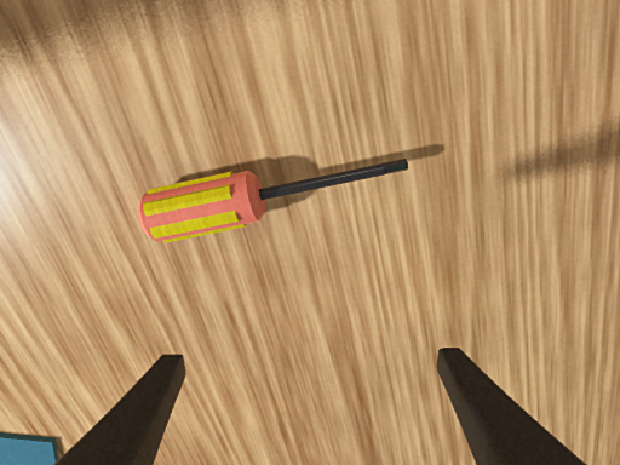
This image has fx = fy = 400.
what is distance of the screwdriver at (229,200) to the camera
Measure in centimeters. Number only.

17

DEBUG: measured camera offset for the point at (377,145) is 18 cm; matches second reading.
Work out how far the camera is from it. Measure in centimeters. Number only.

18

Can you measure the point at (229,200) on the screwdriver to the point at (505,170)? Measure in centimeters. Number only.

12

